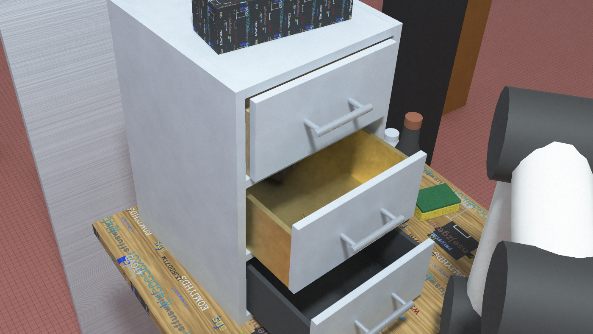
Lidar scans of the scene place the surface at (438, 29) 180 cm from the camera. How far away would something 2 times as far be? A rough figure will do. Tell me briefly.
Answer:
That comes to 360 cm.
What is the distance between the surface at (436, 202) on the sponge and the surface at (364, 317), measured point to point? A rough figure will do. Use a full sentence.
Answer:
Going straight from the surface at (436, 202) on the sponge to the surface at (364, 317) covers 28 cm.
